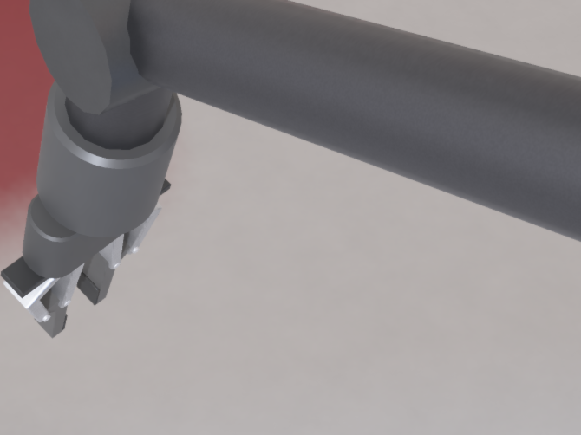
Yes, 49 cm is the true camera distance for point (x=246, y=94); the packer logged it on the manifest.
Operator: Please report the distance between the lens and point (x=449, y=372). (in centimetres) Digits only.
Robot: 187.6
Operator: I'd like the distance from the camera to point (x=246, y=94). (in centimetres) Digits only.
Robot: 49
